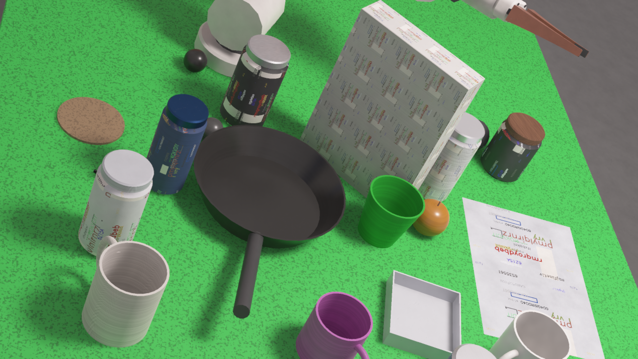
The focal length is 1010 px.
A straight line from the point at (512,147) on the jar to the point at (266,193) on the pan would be 1.5 ft long.
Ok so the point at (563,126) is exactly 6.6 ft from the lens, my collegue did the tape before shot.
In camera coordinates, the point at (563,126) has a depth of 6.6 ft.
